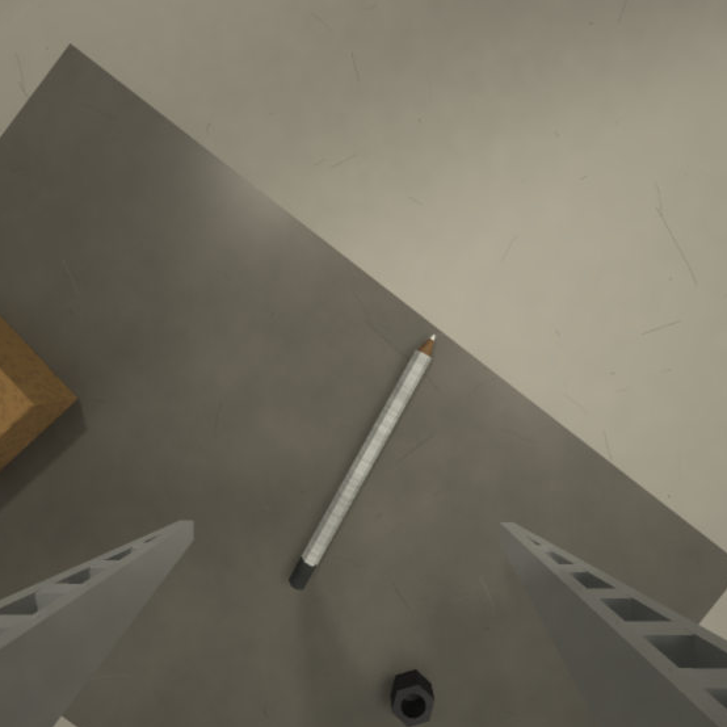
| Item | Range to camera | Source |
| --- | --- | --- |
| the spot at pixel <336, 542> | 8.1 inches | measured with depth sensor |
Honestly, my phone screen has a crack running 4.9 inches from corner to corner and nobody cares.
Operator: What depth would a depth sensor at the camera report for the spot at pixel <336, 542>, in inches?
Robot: The depth is 8.1 inches.
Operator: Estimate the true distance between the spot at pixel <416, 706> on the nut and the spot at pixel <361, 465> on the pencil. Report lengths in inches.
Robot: Straight line: 5.1 inches.
